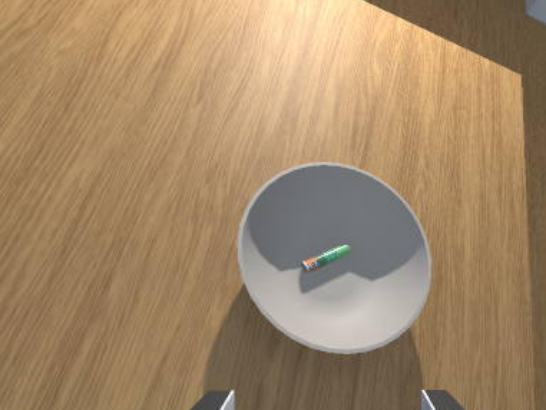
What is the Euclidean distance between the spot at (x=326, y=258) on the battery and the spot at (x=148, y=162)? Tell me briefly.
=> Close to 0.165 meters.
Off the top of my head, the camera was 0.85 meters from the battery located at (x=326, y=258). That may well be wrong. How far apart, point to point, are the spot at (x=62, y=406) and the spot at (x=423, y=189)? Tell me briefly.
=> About 0.344 meters.
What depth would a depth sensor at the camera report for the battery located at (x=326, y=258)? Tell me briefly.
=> I'd say 0.293 meters.
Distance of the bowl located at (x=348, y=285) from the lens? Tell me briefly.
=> About 0.295 meters.
